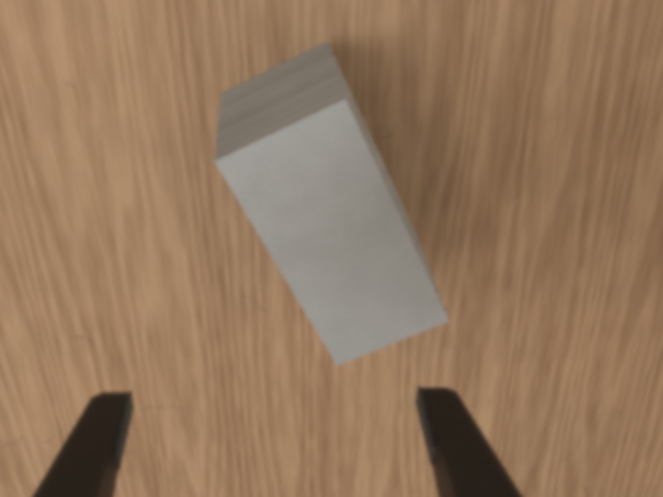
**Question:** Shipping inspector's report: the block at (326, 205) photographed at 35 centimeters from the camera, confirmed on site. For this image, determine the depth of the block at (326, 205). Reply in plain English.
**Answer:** It's 35 centimeters away.

